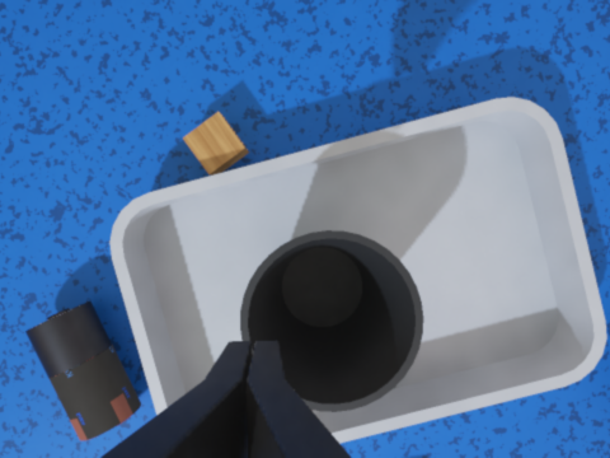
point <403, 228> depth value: 26.4 centimetres
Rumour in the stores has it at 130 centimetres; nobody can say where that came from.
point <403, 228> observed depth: 26.4 centimetres
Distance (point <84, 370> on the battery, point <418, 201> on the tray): 18.7 centimetres
